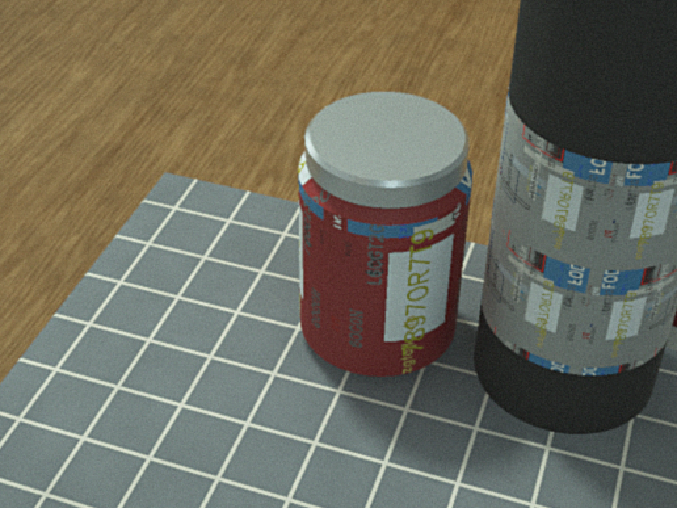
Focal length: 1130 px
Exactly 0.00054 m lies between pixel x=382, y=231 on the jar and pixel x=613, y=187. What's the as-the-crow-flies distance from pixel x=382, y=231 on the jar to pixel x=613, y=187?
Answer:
I think there's been a mix-up: it looks like 0.102 m, not 0.00054 m.
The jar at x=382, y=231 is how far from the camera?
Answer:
0.485 m from the camera.
